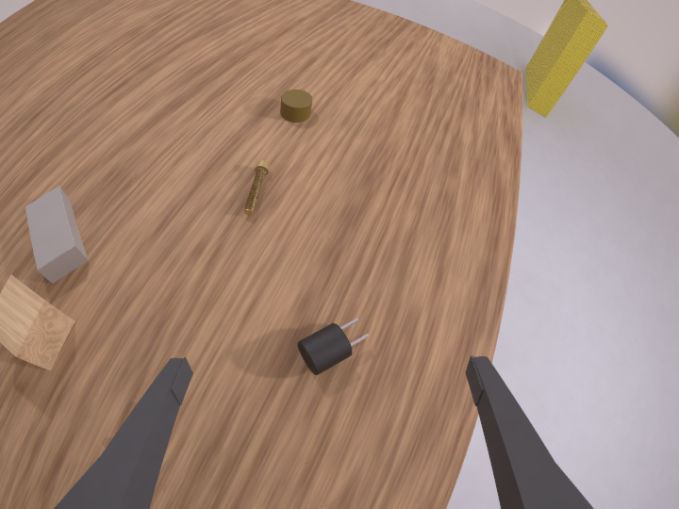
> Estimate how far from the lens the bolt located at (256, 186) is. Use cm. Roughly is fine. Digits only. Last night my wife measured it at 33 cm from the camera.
33
